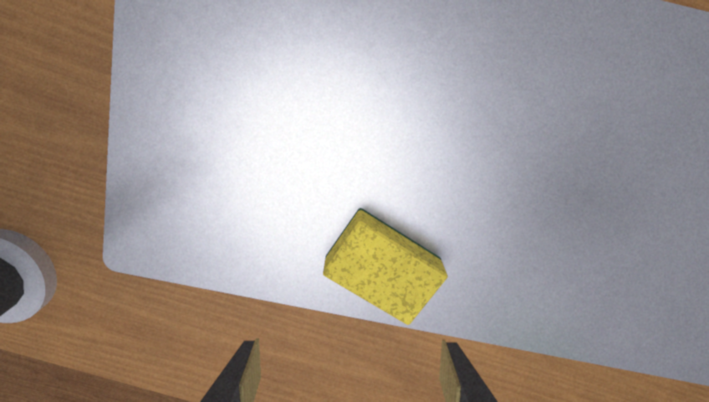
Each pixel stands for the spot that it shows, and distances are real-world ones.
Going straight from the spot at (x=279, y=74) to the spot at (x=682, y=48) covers 33 cm.
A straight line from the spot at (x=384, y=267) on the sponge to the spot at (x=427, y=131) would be 12.3 cm long.
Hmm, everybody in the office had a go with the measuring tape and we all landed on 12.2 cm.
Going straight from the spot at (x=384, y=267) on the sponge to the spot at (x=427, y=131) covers 12.2 cm.
